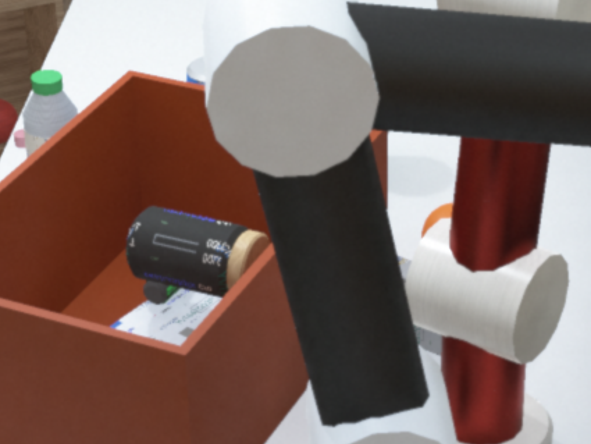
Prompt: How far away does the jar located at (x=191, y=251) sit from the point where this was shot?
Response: around 160.1 cm

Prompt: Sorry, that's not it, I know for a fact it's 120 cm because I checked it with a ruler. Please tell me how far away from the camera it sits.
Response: 120 cm

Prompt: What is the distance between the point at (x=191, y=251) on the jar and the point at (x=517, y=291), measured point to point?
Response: around 21.9 cm

